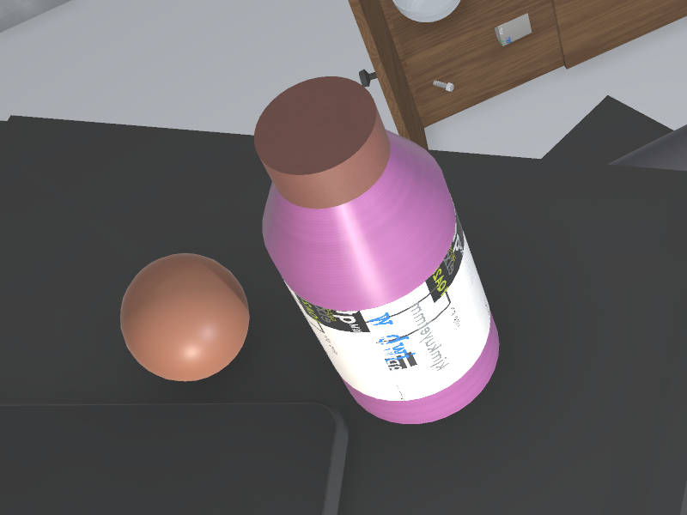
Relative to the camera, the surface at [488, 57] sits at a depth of 232 centimeters.
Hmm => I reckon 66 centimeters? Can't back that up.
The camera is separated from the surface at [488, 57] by 232 centimeters.
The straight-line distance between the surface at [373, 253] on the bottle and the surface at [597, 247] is 11 centimeters.
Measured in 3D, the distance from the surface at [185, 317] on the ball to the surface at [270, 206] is 7 centimeters.
